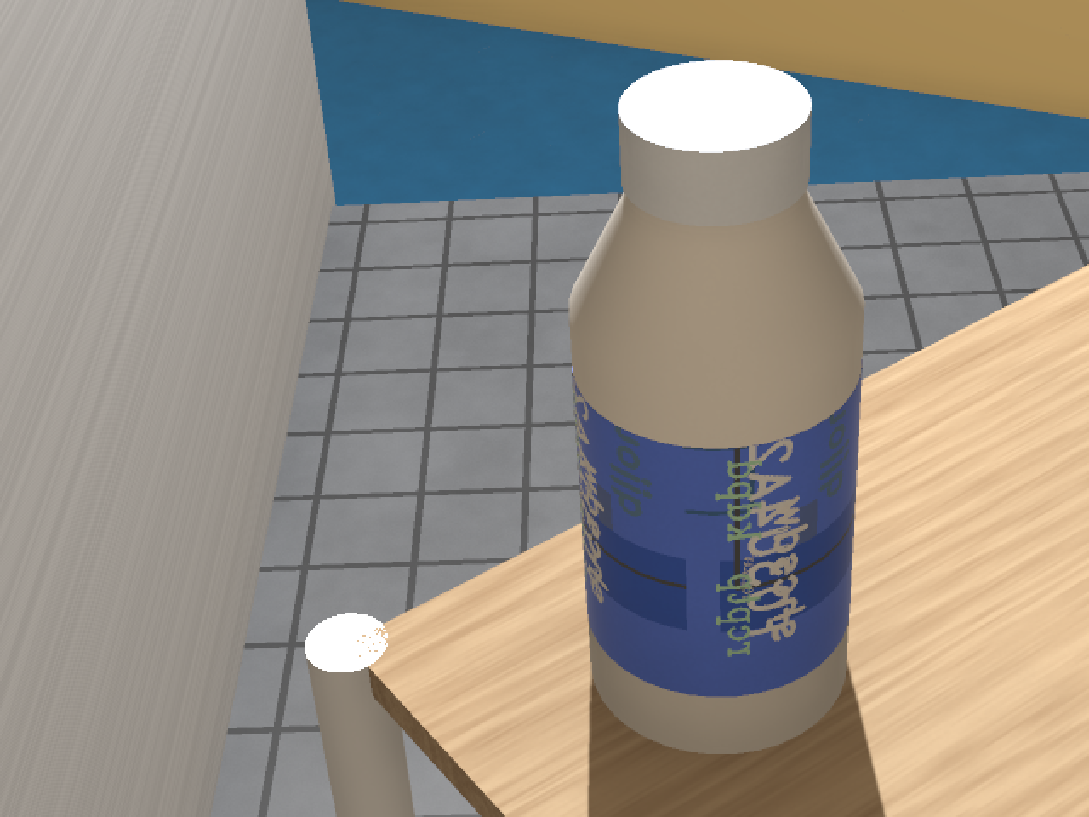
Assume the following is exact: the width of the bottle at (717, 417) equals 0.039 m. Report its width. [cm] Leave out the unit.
3.9
